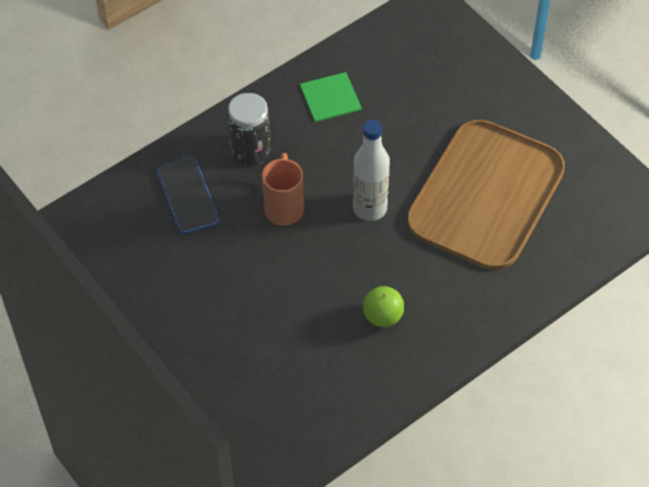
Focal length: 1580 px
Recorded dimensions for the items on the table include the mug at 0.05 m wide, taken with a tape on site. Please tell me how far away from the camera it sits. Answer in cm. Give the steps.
Real size = 5.0 cm (from the question)
Endpoints: (264, 189), (302, 188)
Size in pixels = √((302 - 264)² + (189 - 188)²) = 38 px
Distance = focal length × real size / size in pixels = 1580 × 5.0 / 38 = 207.9 cm
